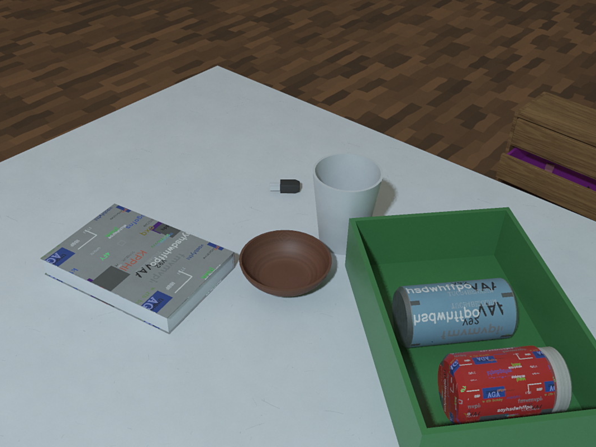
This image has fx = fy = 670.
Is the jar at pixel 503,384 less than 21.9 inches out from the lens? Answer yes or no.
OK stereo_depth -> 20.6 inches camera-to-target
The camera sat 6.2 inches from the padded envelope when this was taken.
yes
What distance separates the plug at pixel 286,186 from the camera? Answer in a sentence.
The depth is 31.8 inches.
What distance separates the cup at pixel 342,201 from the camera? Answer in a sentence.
The camera is 26.4 inches from the cup at pixel 342,201.
